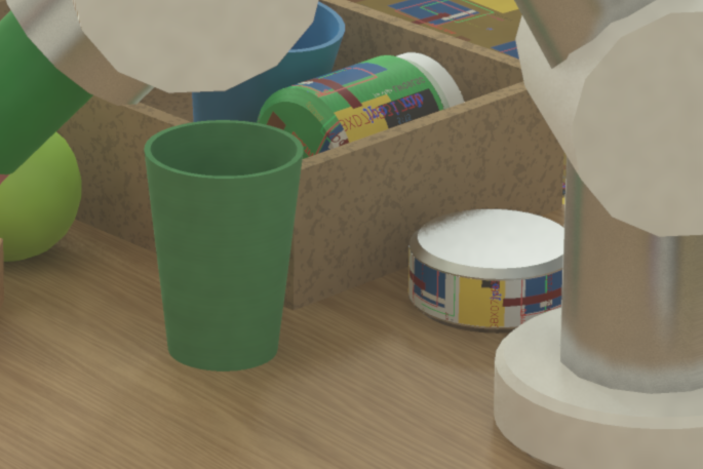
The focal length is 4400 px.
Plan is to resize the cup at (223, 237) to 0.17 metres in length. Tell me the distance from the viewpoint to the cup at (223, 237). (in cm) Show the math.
Physical span ≈ 12.4 cm
Opposite edges: (224, 120), (224, 370)
Apparent span = 370 − 120 = 250 px
Depth = focal length × physical span ÷ apparent span = 4400 × 12.4 ÷ 250 = 218.2 cm
